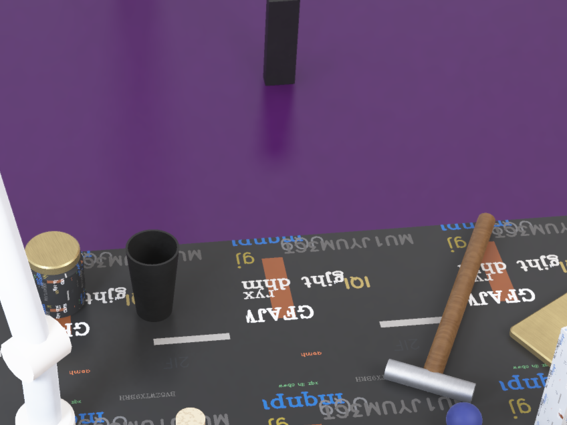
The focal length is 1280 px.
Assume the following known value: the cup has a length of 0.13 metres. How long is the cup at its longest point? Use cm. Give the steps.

Physical span: about 13.0 cm (from the question)
Answer: 13.0 cm
